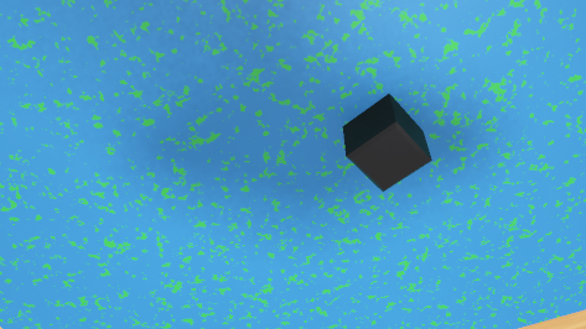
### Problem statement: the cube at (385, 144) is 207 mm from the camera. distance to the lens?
It's 207 mm.

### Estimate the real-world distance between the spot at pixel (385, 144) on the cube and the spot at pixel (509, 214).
Straight line: 82 mm.

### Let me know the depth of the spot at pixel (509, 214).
The camera is 254 mm from the spot at pixel (509, 214).

